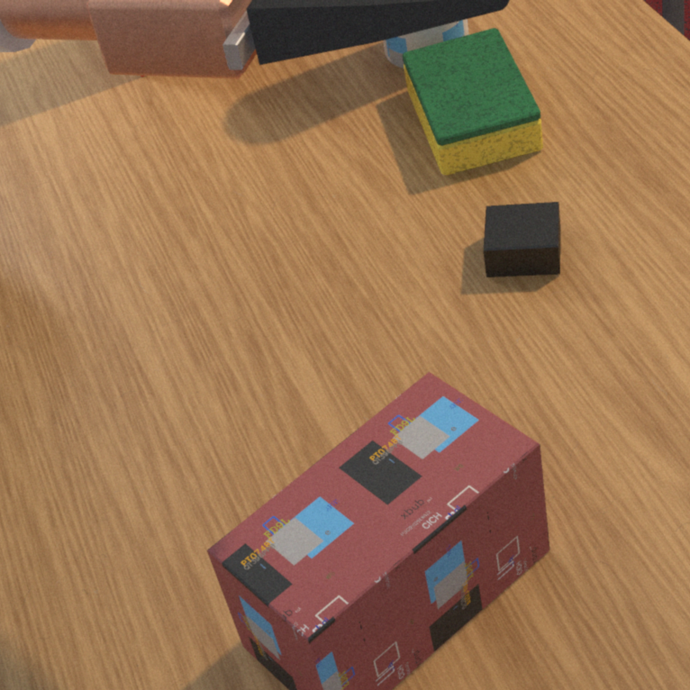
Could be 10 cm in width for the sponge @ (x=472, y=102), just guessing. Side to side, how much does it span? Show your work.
Distance ≈ 82.7 cm
Edge pixels: (418, 116), (527, 86)
Apparent span = √((527 - 418)² + (116 - 86)²) = 113 px
Focal length ≈ 1440 px
True span = distance × apparent span / focal length = 82.7 × 113 / 1440 = 6.5 cm
